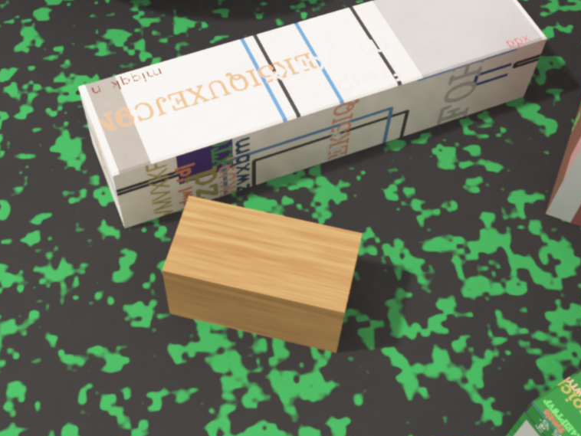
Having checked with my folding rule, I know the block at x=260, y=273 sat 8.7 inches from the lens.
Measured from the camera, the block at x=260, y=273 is 8.7 inches away.
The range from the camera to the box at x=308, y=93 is 9.8 inches.
